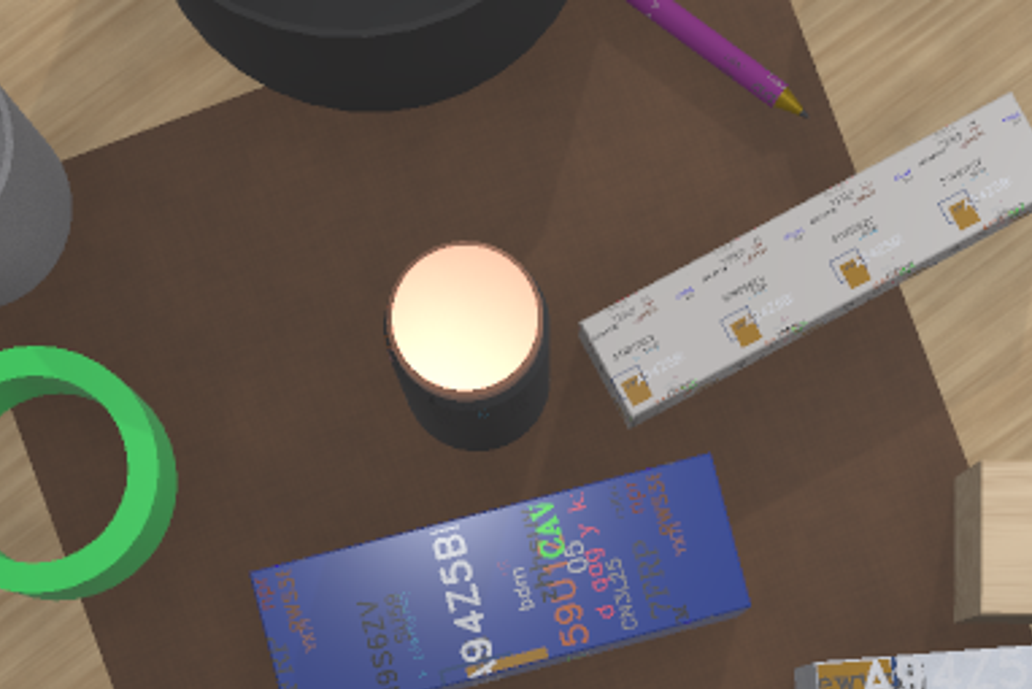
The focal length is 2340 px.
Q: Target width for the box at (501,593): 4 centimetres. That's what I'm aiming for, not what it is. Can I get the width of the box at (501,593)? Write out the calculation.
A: Depth ≈ 91.7 cm
Opposite edges: (480, 515), (521, 671)
Size in pixels = √((521 - 480)² + (671 - 515)²) = 161 px
Actual size = depth × size in pixels / focal length = 91.7 × 161 / 2340 = 6.3 cm
